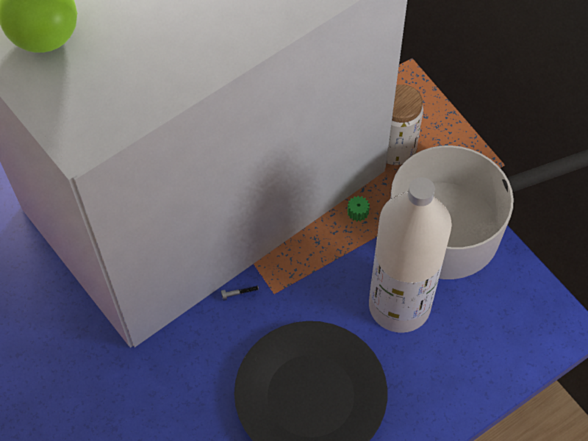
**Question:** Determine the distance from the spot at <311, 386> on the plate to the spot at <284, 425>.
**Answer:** 0.07 m

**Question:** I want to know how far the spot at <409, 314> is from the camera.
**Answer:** Roughly 1.39 m.

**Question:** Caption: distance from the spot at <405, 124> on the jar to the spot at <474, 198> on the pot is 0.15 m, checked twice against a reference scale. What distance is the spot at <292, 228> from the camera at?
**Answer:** The camera is 1.38 m from the spot at <292, 228>.

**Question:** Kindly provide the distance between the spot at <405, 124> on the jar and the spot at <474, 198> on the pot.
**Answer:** You said it's 0.15 m.

